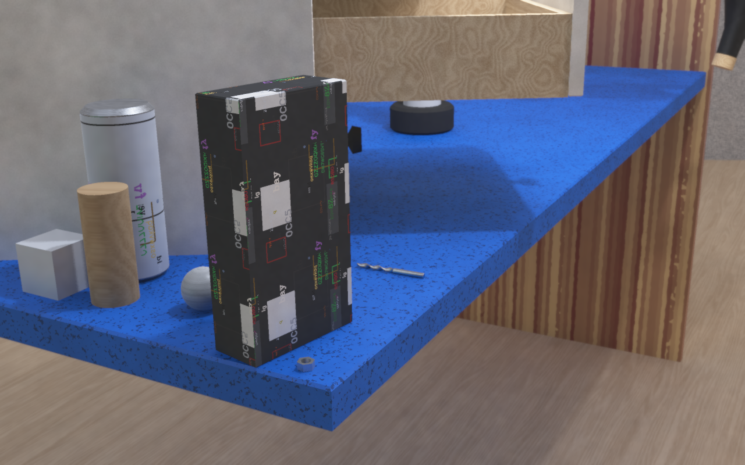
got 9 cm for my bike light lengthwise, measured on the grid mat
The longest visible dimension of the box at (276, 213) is 16.8 cm.
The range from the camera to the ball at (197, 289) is 59.5 cm.
